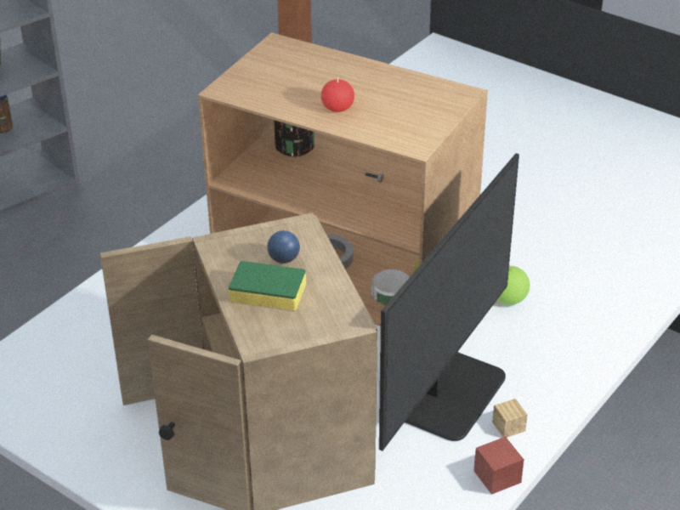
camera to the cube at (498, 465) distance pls 235 cm
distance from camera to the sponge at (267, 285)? 222 cm
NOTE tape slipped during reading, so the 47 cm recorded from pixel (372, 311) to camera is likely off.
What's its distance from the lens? 276 cm
